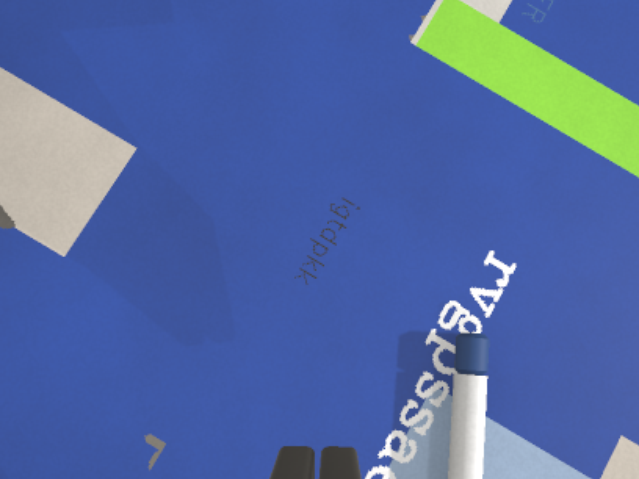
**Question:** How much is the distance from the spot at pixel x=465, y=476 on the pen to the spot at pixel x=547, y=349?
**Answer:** About 34 millimetres

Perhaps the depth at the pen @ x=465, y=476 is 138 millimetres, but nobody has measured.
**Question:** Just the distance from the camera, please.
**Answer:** About 143 millimetres

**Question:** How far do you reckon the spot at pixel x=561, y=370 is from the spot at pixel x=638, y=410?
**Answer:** About 20 millimetres

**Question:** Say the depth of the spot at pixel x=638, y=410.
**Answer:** About 154 millimetres

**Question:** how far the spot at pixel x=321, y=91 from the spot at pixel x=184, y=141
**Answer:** About 34 millimetres

